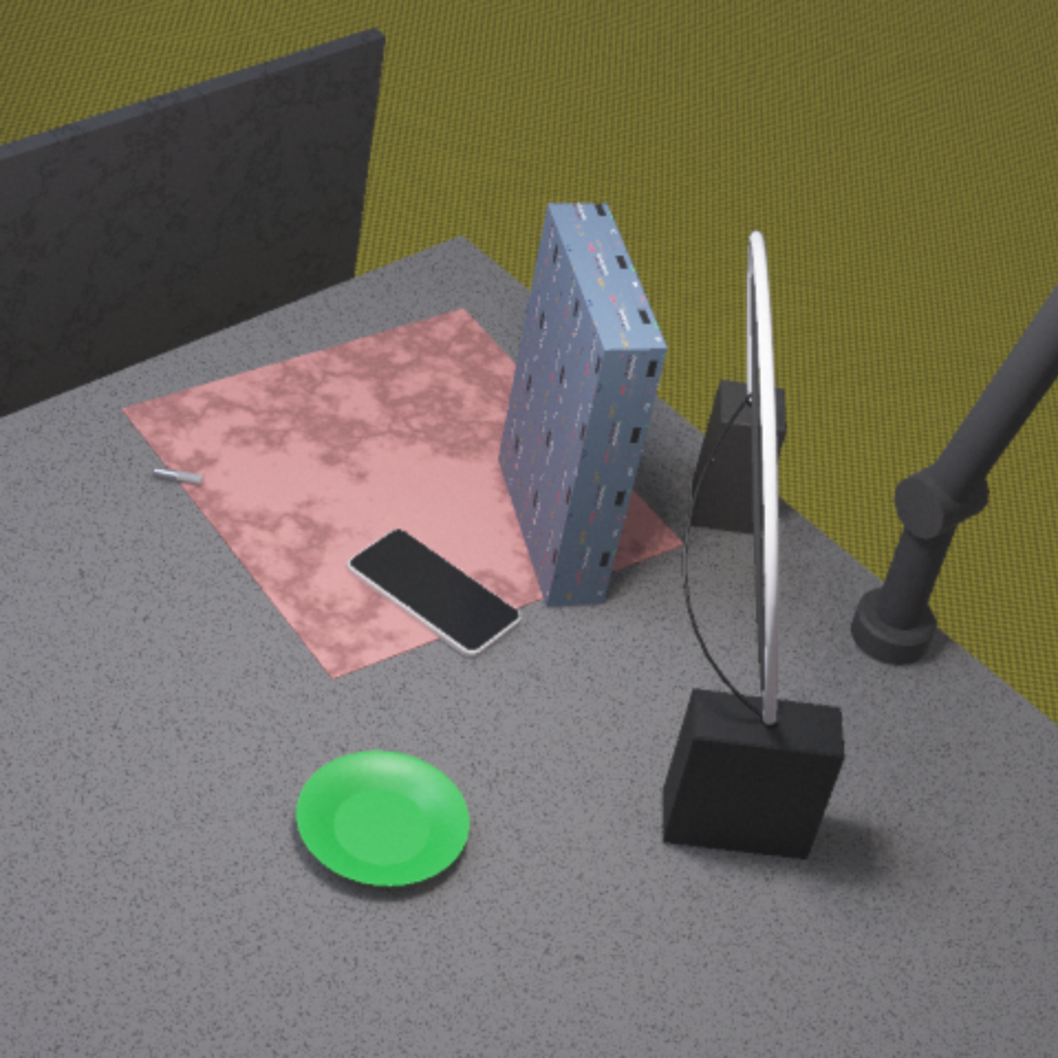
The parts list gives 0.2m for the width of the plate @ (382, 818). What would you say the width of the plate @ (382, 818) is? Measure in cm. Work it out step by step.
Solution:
Real size ~ 20.0 cm, as given
No estimate is needed, so the answer is 20.0 cm.
